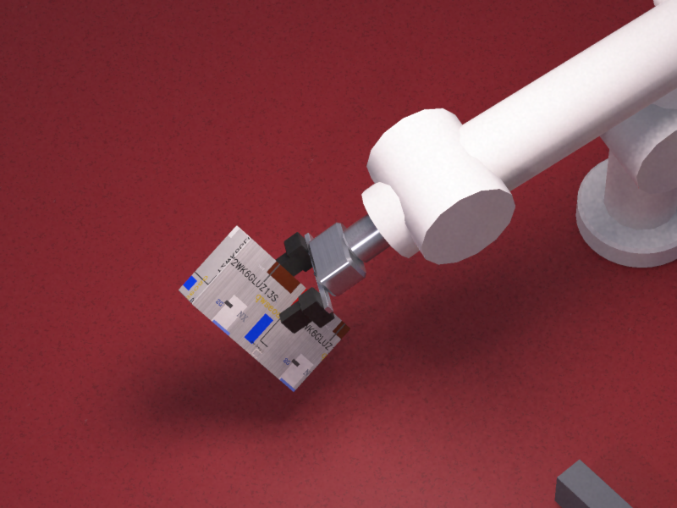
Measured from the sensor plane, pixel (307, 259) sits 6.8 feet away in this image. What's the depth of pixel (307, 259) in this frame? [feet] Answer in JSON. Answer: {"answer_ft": 6.8}
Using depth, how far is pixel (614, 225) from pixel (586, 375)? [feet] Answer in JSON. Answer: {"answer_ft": 0.5}
